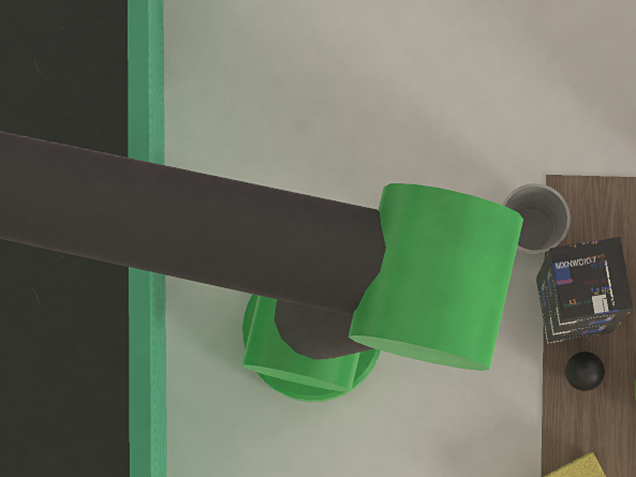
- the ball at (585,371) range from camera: 7.6 feet
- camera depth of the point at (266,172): 7.9 feet
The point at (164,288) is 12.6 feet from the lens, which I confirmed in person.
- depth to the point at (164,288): 12.6 feet
